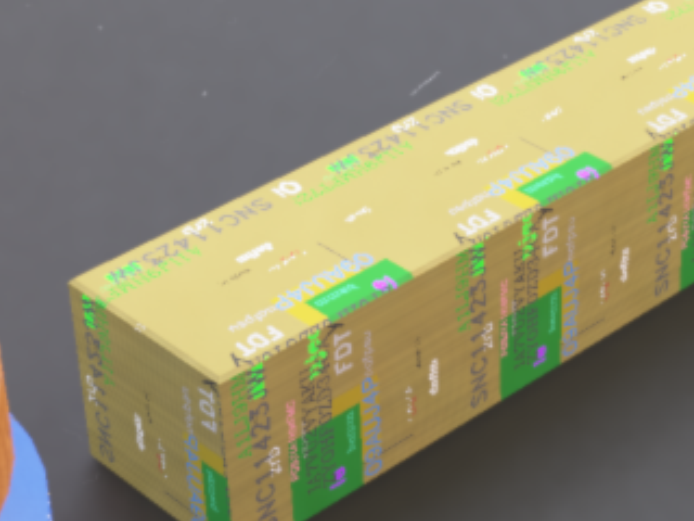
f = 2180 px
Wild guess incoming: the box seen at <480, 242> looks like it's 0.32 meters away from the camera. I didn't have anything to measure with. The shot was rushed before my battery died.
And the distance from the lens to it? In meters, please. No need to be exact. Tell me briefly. 0.38 meters from the camera.
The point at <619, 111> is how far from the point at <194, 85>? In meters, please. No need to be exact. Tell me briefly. Close to 0.13 meters.
